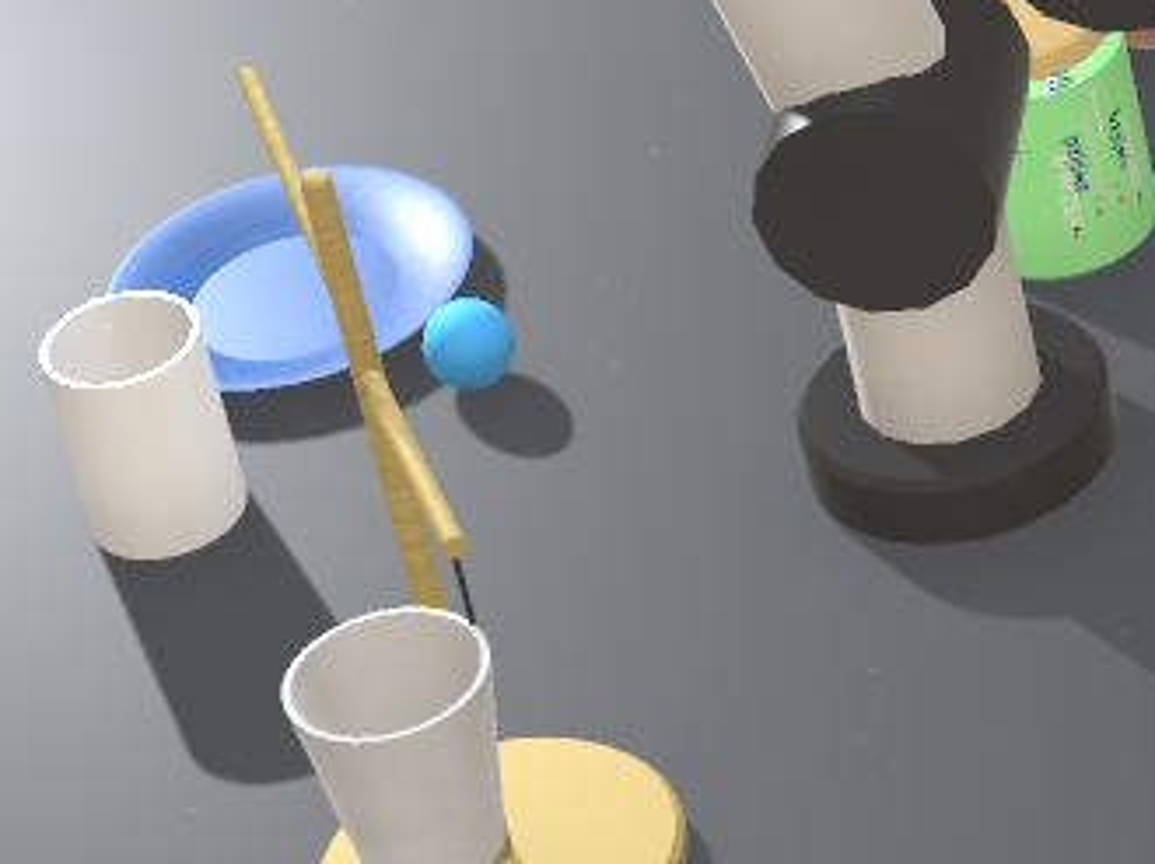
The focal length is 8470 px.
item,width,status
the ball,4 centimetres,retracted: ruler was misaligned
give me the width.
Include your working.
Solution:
Distance ≈ 366.3 cm
Endpoints: (435, 376), (500, 311)
Apparent size = √((500 − 435)² + (376 − 311)²) = 92 px
Physical size = distance × apparent size ÷ focal length = 366.3 × 92 ÷ 8470 = 4.0 cm
